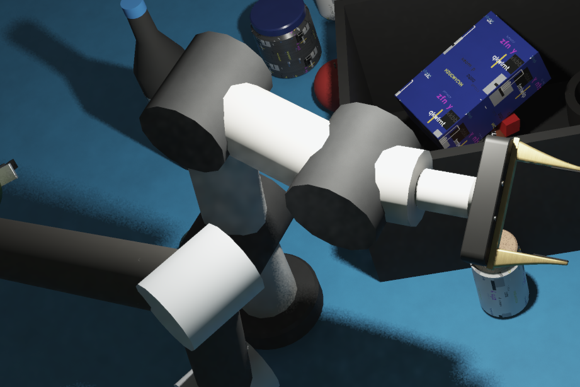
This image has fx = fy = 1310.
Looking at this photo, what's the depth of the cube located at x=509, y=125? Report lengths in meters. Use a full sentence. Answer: The camera depth at the cube located at x=509, y=125 is 1.67m.
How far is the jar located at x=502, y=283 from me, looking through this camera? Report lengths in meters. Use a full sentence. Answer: The jar located at x=502, y=283 sits 1.55m from the camera.
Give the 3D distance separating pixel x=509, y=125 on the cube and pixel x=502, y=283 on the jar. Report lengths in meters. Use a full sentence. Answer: The distance from pixel x=509, y=125 on the cube to pixel x=502, y=283 on the jar is 0.23m.
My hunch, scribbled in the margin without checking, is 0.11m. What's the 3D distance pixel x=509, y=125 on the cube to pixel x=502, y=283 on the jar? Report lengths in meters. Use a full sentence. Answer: From pixel x=509, y=125 on the cube to pixel x=502, y=283 on the jar it is 0.23m.
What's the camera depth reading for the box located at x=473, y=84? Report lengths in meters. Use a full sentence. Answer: The box located at x=473, y=84 is at a depth of 1.64m.
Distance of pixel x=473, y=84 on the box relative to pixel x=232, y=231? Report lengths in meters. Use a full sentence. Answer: A straight line from pixel x=473, y=84 on the box to pixel x=232, y=231 would be 0.37m long.
